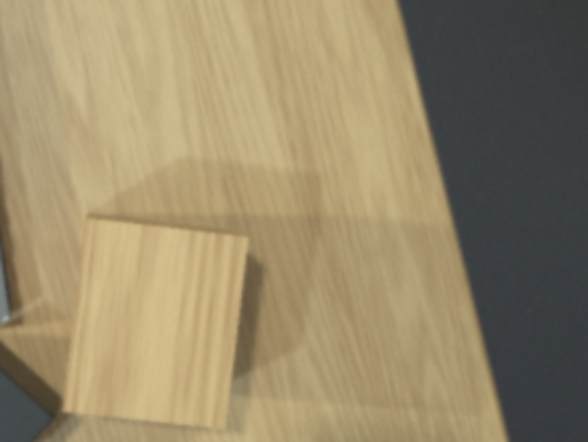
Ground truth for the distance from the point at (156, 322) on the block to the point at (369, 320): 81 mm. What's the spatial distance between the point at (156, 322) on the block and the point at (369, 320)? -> 81 mm
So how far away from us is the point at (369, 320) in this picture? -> 300 mm
